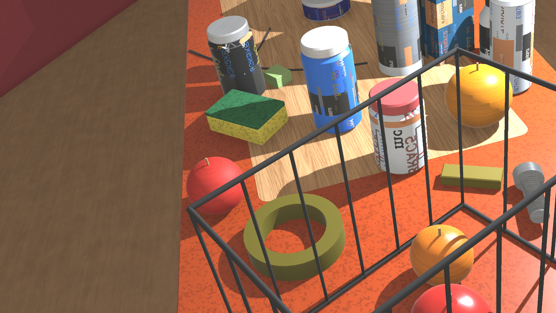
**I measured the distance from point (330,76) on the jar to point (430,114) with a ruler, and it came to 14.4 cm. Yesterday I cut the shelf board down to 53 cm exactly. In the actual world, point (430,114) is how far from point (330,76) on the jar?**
I'll go with the given 14.4 cm.

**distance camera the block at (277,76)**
90.1 cm from the camera.

